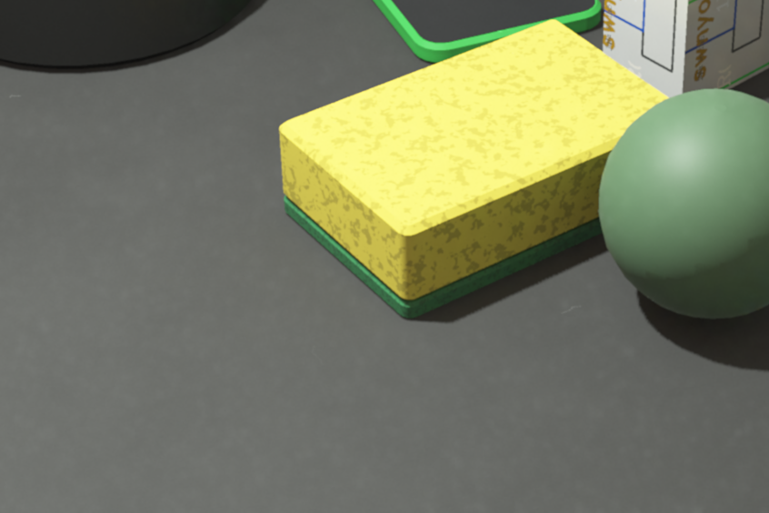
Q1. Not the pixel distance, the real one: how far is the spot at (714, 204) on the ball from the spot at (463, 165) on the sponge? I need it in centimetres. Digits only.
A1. 8.6

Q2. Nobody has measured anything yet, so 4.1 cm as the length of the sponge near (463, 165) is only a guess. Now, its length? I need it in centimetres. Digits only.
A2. 11.9

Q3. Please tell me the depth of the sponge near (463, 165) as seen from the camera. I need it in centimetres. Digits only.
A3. 64.6

